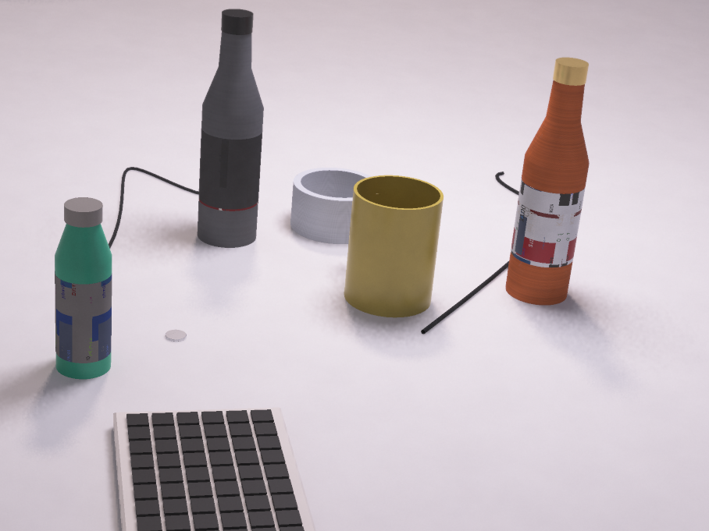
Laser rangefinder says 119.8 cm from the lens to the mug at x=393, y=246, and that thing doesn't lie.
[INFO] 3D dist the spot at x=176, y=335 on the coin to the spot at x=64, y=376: 11.1 cm
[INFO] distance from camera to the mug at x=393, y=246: 119.8 cm
